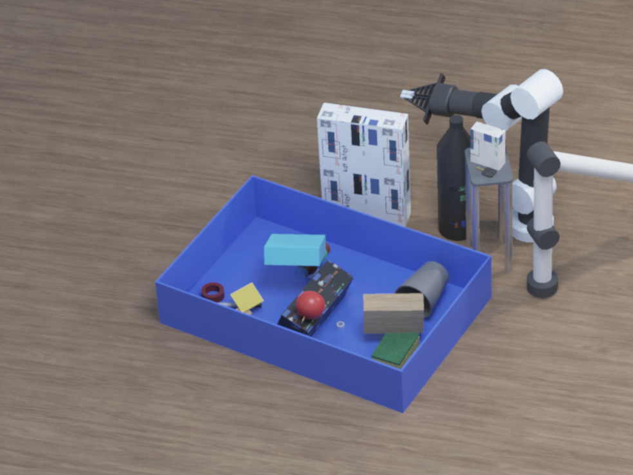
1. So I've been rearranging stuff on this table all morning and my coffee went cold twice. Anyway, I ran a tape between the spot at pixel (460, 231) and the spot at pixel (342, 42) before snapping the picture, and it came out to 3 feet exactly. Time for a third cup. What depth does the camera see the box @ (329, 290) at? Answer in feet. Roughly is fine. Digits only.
20
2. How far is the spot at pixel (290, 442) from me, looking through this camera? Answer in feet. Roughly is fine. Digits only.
19
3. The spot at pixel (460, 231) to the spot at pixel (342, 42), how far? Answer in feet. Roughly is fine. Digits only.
3
